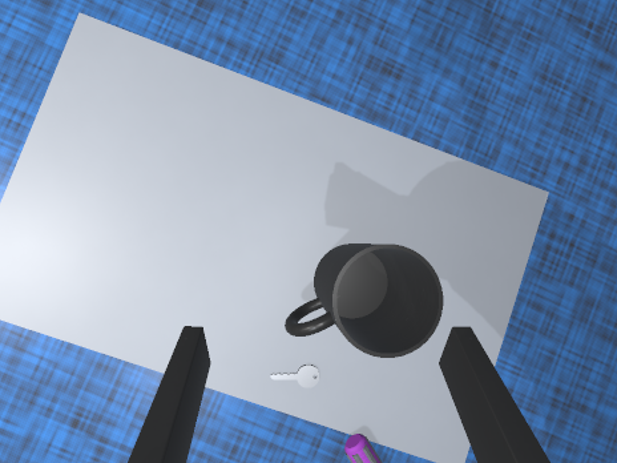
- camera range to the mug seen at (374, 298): 347mm
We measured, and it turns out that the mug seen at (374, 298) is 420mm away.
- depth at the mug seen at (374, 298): 420mm
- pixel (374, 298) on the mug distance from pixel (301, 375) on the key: 128mm
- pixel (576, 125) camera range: 460mm
